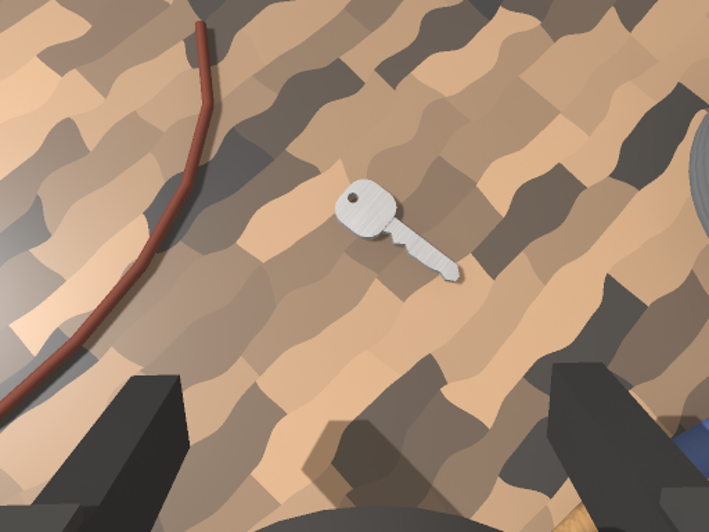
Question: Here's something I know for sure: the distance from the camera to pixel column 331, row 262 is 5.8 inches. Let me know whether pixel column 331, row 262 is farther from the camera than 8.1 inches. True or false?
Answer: False

